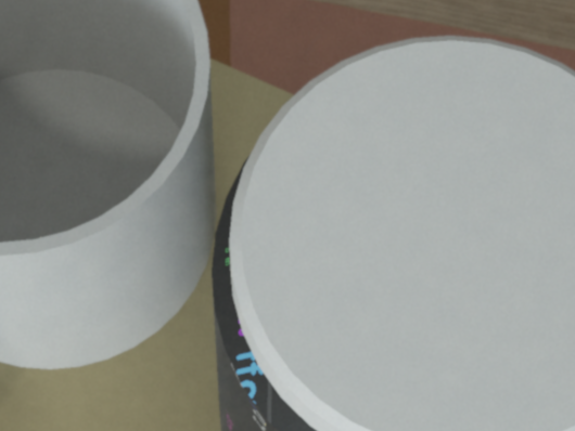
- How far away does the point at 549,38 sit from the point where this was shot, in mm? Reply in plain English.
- It's 2106 mm away.
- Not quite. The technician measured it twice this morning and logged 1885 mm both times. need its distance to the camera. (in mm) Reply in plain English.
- That's given as 1885 mm.
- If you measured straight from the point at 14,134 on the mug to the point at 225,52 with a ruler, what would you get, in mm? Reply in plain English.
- It comes to 503 mm.
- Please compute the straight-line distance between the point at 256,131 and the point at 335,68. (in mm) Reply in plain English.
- I get 135 mm.
